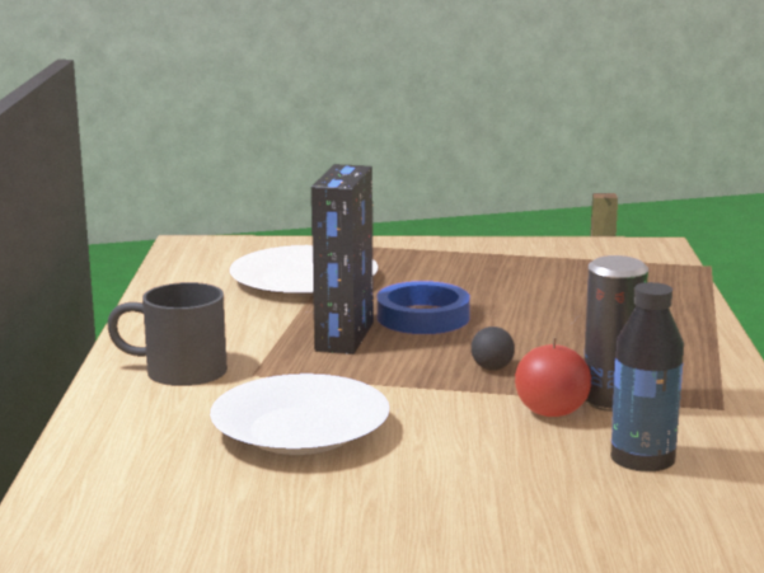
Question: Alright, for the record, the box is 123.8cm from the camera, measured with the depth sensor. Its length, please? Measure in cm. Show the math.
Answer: Depth = 123.8 cm (from the question)
Edge pixels: (341, 164), (344, 353)
Apparent span = sqrt((344 - 341)^2 + (353 - 164)^2) = 189 px
Focal length: about 1370 px
Physical span = depth * apparent span / focal length = 123.8 * 189 / 1370 = 17.1 cm
